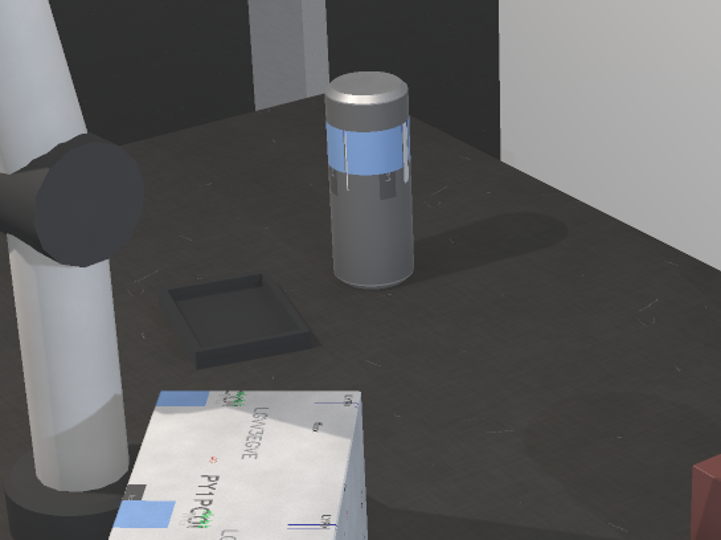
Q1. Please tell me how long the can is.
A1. 0.14 m

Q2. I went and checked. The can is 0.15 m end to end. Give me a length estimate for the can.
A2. 0.15 m

